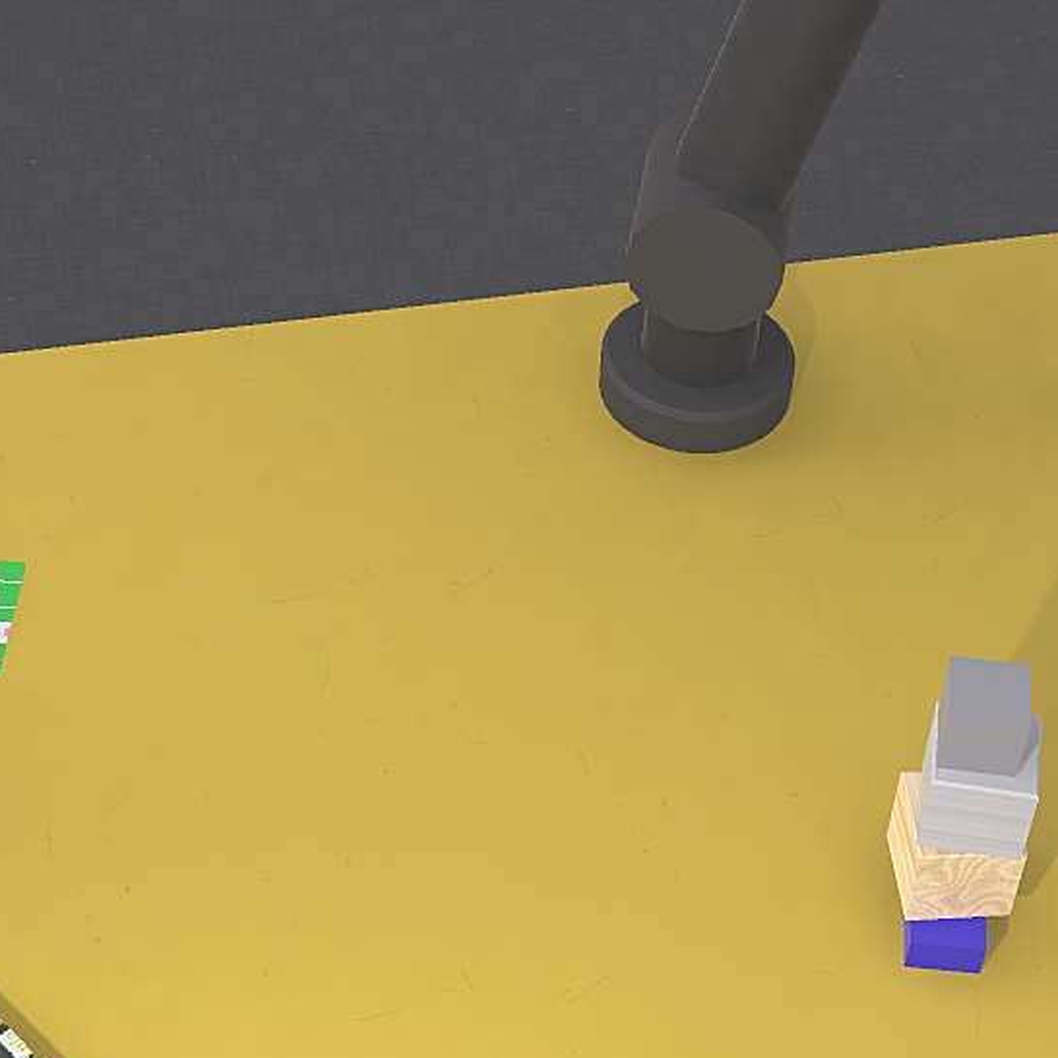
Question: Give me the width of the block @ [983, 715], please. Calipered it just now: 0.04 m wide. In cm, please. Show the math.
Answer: True size = 4.0 cm (your figure)
So the width is 4.0 cm.
